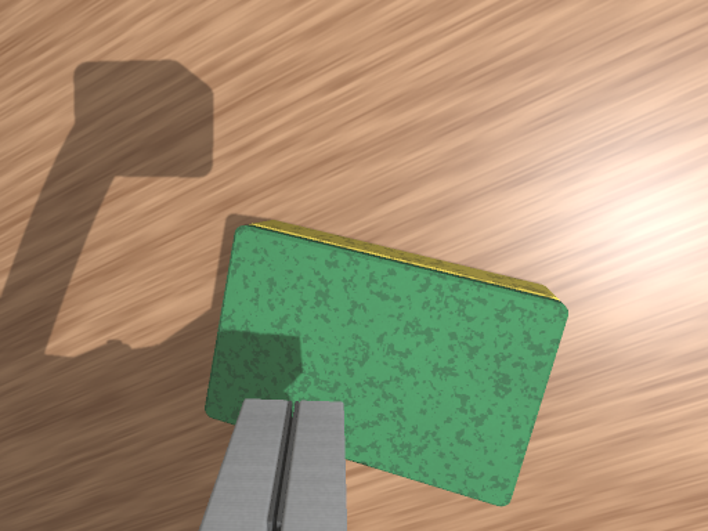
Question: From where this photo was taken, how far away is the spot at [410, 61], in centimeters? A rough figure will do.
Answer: 16

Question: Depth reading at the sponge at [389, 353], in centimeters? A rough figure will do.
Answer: 14

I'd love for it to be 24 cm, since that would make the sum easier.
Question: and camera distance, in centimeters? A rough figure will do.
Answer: 14

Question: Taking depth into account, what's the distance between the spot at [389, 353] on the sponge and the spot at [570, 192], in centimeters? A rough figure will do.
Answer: 7

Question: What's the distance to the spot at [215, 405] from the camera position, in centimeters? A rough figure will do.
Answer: 16

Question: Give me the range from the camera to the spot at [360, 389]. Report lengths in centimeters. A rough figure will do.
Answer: 15

